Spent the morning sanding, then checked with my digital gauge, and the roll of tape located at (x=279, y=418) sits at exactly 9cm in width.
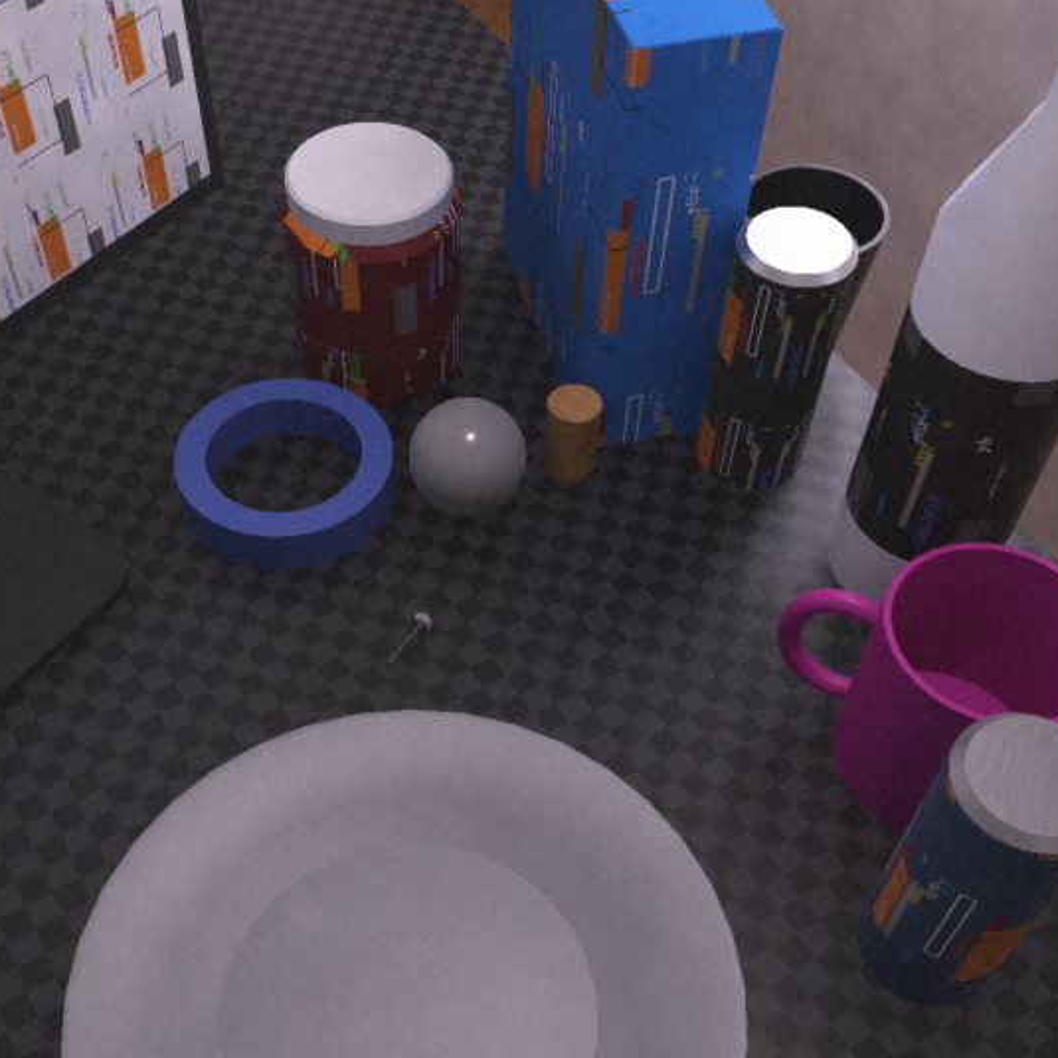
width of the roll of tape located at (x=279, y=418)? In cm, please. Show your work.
True span = 9.0 cm, as given
Answer: 9.0 cm
